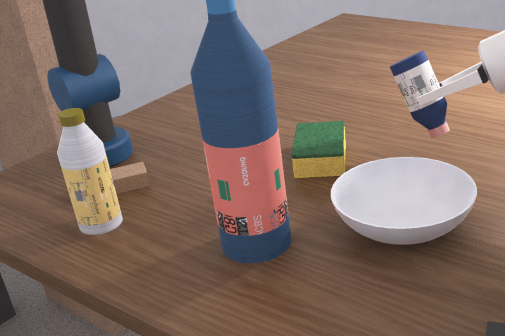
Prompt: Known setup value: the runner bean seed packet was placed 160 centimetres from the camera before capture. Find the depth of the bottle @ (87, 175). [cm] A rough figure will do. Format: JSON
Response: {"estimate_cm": 90}

